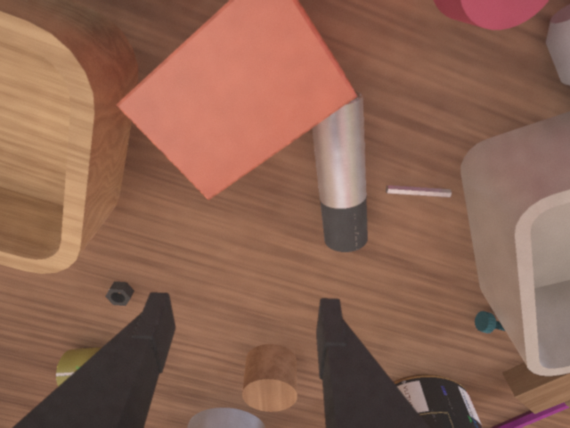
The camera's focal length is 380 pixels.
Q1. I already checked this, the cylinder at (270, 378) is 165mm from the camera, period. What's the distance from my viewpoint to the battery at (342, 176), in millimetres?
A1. The depth is 116mm.

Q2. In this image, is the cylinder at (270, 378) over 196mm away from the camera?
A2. no

